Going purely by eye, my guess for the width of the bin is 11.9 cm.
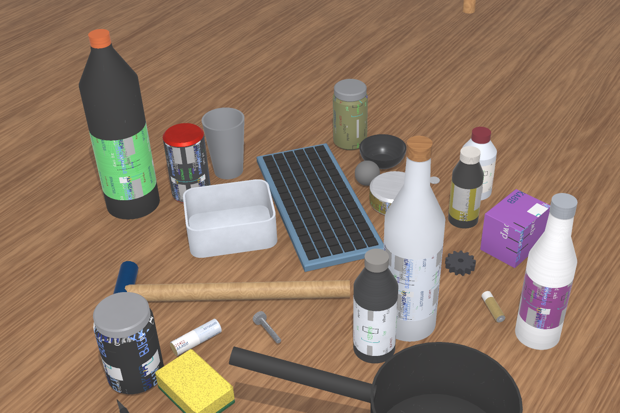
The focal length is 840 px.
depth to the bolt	115.9 cm
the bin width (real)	14.6 cm
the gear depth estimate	124.2 cm
